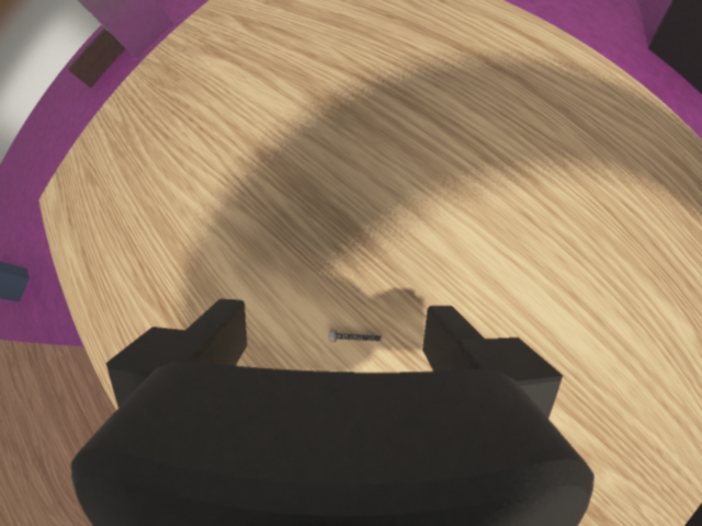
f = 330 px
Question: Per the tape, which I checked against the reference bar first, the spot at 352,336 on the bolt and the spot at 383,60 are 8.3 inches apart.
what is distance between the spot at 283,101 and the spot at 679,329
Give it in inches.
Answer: 13.4 inches

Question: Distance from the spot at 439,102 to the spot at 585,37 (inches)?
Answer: 69.7 inches

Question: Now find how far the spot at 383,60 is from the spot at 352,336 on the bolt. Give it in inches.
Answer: 8.3 inches

